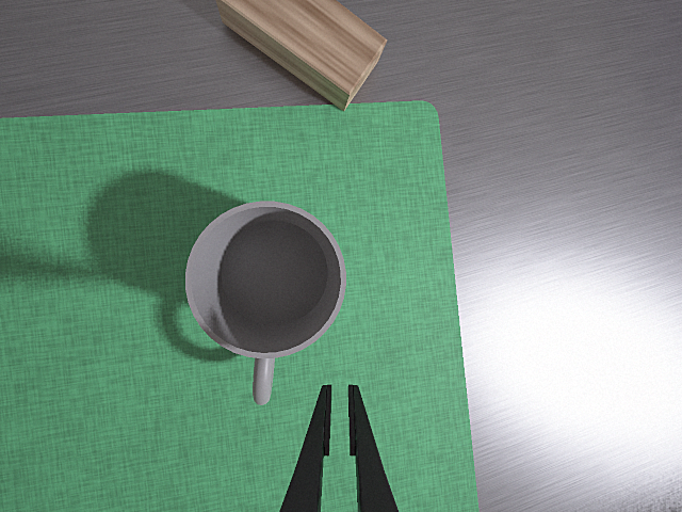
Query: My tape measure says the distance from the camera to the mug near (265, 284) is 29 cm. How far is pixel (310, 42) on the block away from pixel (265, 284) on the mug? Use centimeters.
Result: Around 19.3 cm
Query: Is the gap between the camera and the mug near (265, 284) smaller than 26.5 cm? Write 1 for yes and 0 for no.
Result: 0
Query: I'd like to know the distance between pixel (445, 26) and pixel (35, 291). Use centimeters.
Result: Around 41.1 cm
